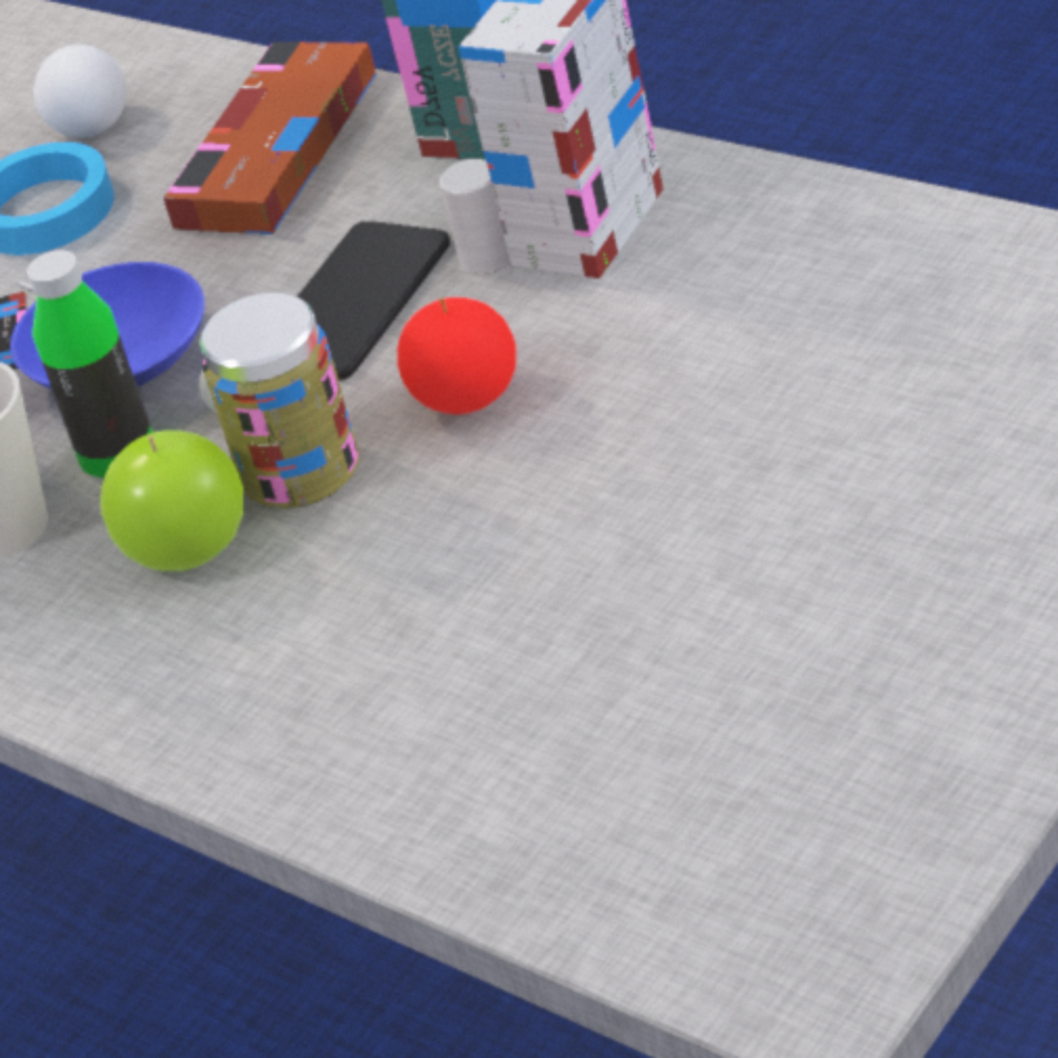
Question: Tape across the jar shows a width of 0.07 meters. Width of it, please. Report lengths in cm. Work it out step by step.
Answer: True size = 7.0 cm (given)
Answer: 7.0 cm
